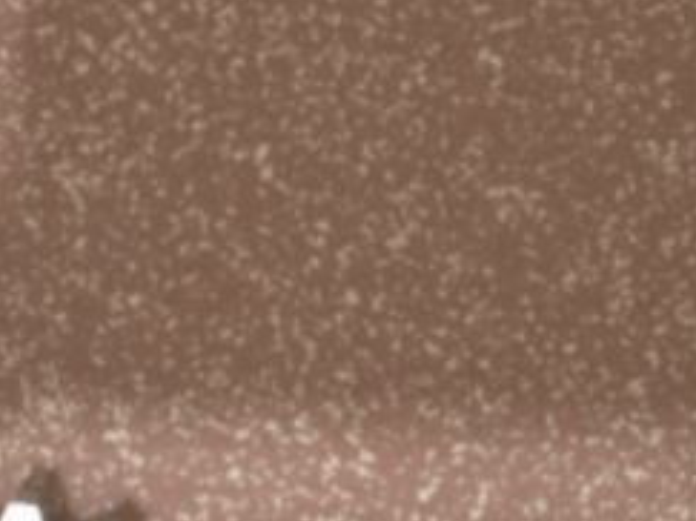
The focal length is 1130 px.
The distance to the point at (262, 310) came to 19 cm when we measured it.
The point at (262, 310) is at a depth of 19 cm.
